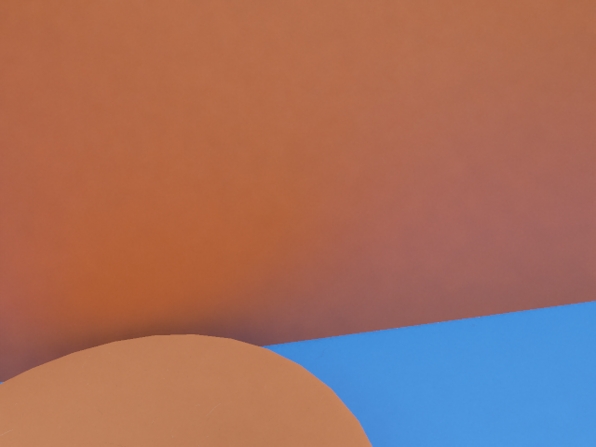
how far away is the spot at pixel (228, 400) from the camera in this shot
about 0.22 m
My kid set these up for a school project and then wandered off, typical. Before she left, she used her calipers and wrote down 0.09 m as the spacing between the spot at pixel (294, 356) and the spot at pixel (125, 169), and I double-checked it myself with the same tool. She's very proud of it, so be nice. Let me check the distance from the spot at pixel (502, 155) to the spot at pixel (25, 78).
about 0.15 m
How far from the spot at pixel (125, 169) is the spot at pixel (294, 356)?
0.09 m
